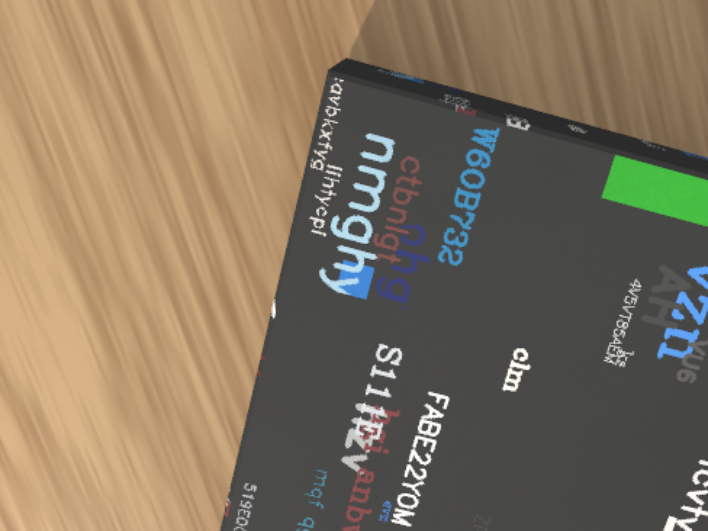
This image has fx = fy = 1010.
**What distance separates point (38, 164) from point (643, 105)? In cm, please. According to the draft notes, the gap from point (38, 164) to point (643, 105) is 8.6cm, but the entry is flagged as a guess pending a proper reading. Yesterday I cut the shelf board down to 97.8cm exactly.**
Approximately 11.2cm.

